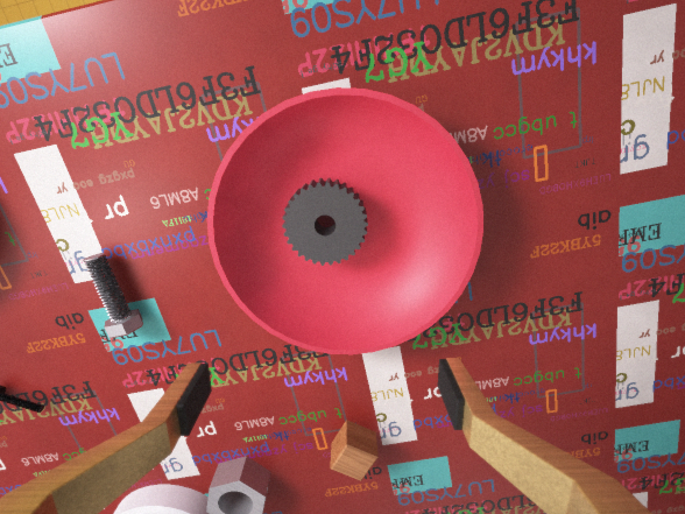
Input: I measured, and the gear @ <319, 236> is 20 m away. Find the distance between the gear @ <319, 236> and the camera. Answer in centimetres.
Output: I think there's been a mix-up: it looks like 20.3 cm, not 20 m.
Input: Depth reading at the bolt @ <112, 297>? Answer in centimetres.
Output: 22.5 cm
